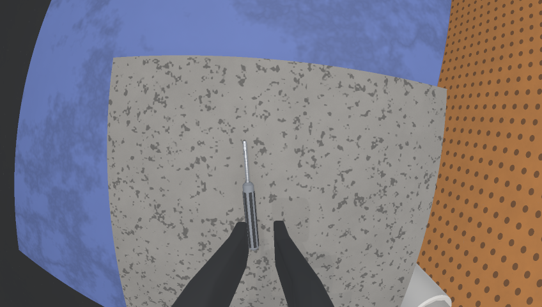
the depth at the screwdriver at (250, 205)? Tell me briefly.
It's roughly 0.263 meters from the lens.

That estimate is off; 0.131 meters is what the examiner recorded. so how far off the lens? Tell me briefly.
The answer is 0.131 meters.

